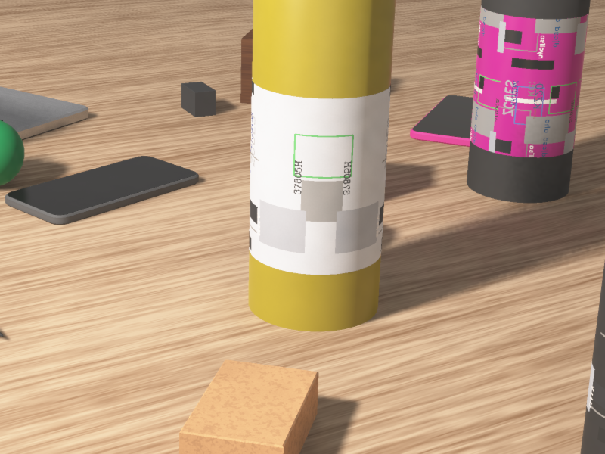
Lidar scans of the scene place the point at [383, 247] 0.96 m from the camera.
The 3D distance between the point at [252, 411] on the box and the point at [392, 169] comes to 0.5 m.
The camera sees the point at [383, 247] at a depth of 0.96 m.
